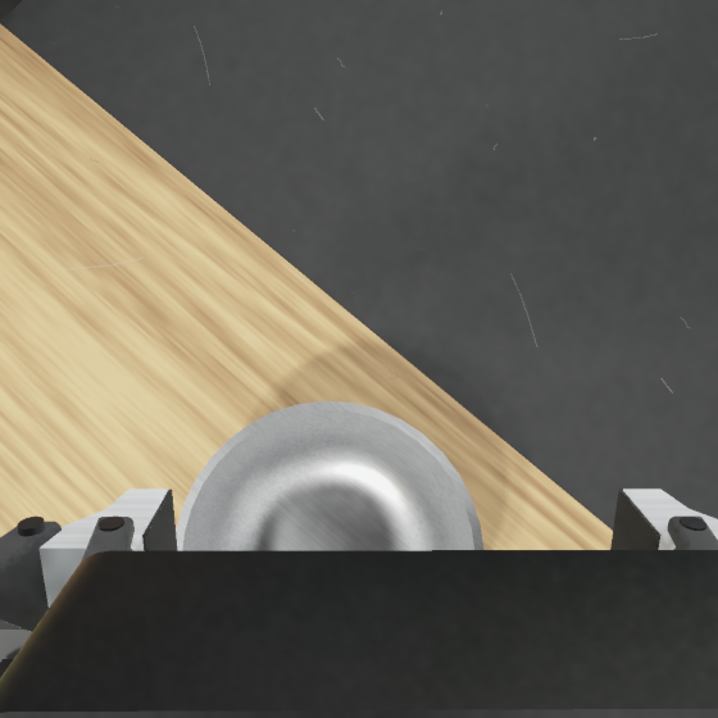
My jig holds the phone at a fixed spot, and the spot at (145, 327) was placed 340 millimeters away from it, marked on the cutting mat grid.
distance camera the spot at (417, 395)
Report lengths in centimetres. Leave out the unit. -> 32.6
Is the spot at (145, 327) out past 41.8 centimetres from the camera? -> no
